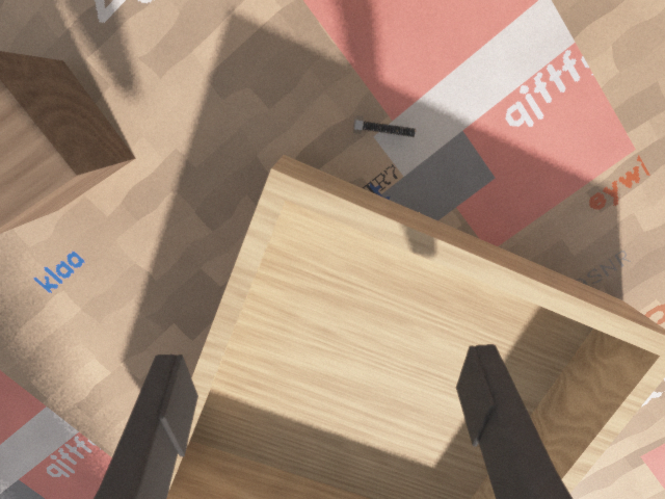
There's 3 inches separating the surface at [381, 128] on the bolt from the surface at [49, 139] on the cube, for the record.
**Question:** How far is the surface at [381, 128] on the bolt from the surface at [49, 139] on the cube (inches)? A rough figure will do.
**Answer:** 3 inches

